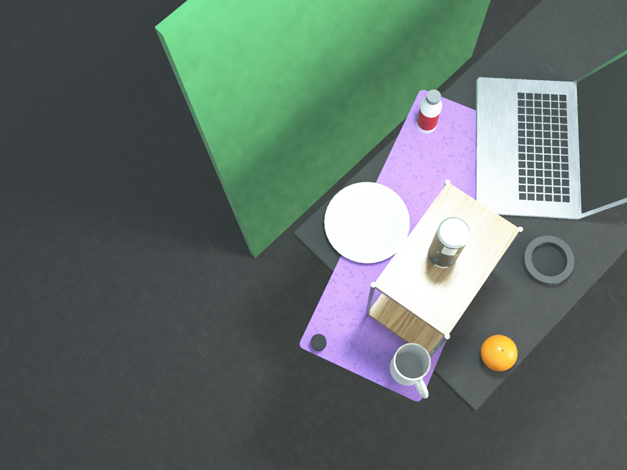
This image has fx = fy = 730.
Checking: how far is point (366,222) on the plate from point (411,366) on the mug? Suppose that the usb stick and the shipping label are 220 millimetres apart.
Straight line: 327 millimetres.
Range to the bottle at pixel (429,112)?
Its depth is about 1566 millimetres.
